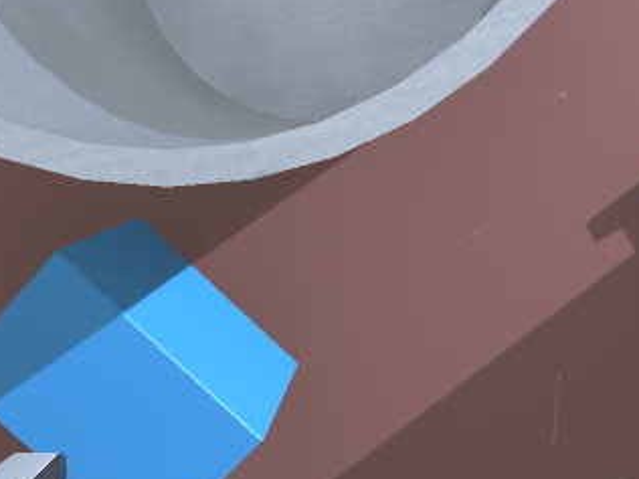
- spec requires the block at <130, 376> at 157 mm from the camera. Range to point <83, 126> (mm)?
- 70 mm.
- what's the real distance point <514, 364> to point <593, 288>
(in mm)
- 24 mm.
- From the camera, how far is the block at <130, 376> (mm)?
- 130 mm.
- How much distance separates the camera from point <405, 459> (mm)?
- 167 mm.
